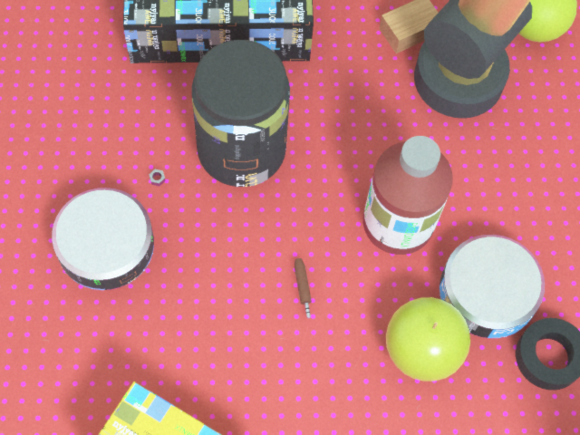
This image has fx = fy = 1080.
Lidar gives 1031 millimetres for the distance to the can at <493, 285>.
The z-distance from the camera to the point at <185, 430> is 921 millimetres.
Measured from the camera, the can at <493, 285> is 1031 millimetres away.
